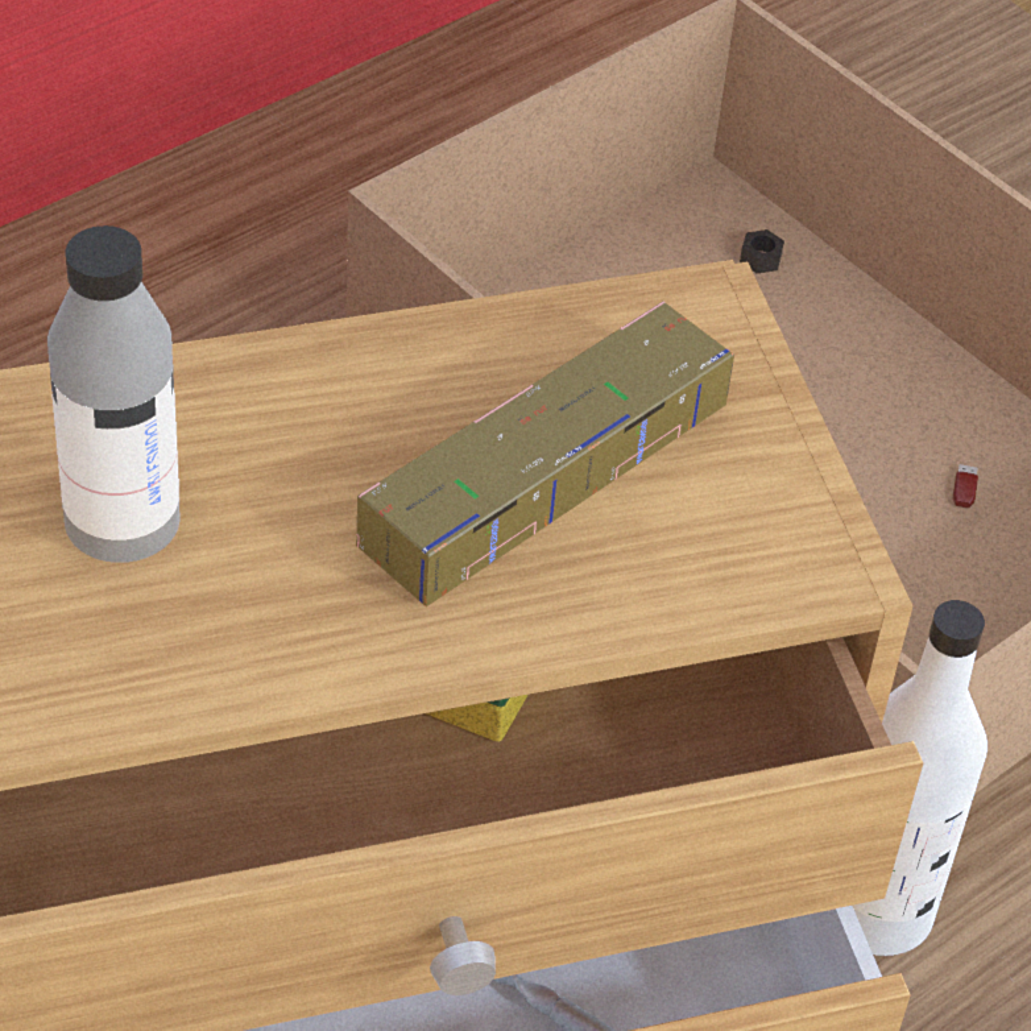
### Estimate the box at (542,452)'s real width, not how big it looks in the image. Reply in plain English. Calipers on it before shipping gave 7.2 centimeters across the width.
7.2 centimeters wide.

